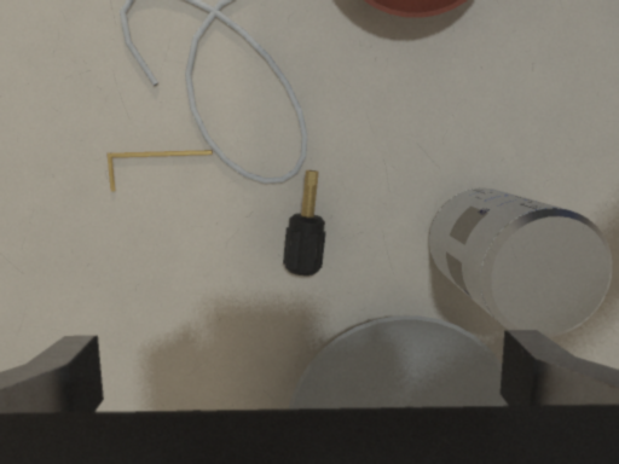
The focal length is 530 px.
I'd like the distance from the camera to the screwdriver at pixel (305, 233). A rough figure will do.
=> 0.36 m
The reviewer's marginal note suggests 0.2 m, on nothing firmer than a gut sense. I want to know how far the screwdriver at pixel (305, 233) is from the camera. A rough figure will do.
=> 0.36 m
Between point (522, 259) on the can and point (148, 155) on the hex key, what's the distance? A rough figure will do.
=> 0.25 m
